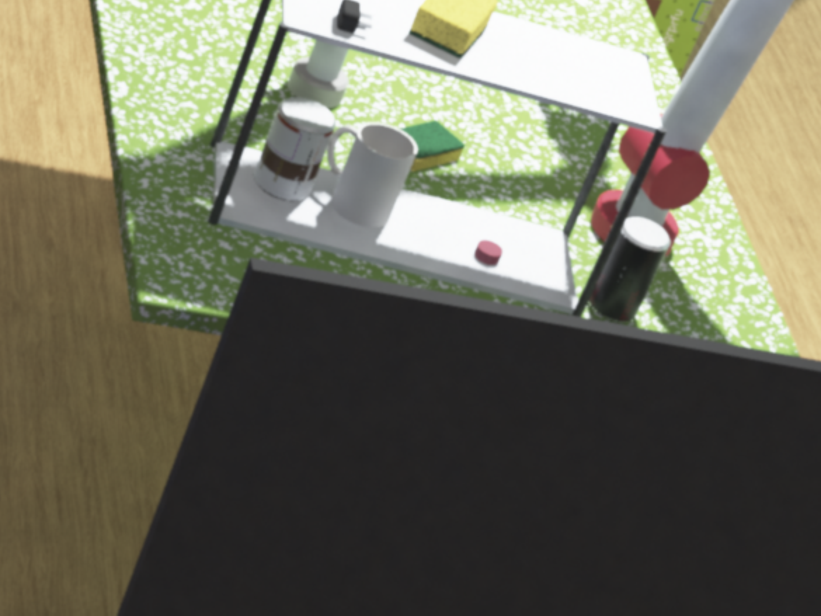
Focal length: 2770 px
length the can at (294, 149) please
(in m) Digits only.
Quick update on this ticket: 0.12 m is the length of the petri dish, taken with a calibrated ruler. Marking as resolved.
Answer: 0.12
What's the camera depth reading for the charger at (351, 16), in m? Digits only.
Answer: 3.21
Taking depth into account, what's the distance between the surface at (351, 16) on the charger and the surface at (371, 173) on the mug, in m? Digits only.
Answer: 0.25
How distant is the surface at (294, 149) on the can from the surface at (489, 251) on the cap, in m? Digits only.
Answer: 0.28
